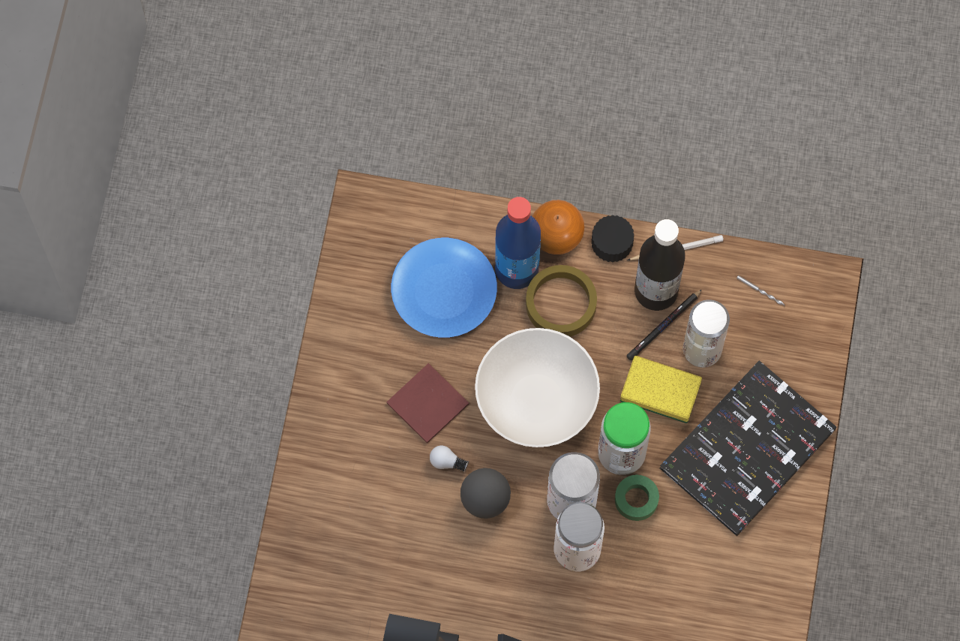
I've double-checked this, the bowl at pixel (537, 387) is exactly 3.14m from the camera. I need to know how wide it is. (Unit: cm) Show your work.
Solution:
Depth = 314.0 cm (your figure)
Endpoints: (487, 421), (588, 353)
Size in the image = sqrt((588 - 487)**2 + (421 - 353)**2) = 122 px
Focal length ~ 2850 px
Real size = depth * size in the image / focal length = 314.0 * 122 / 2850 = 13.4 cm
